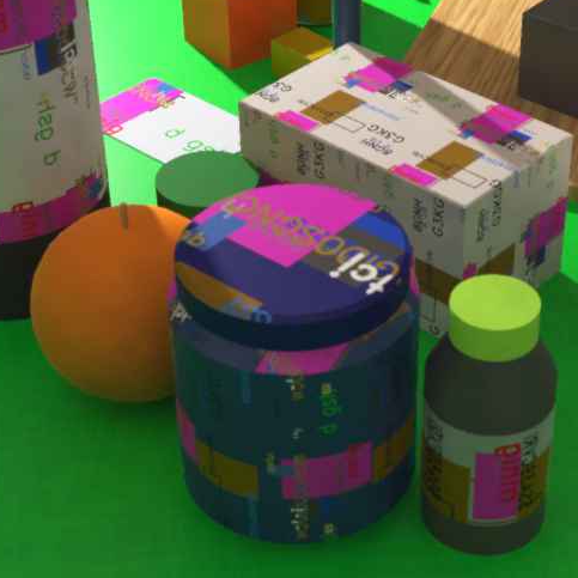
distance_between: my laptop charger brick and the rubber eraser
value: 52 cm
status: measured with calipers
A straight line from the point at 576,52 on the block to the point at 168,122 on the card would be 20.7 cm long.
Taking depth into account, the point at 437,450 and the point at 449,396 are 2.6 cm apart.
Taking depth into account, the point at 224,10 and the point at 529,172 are 25 cm apart.
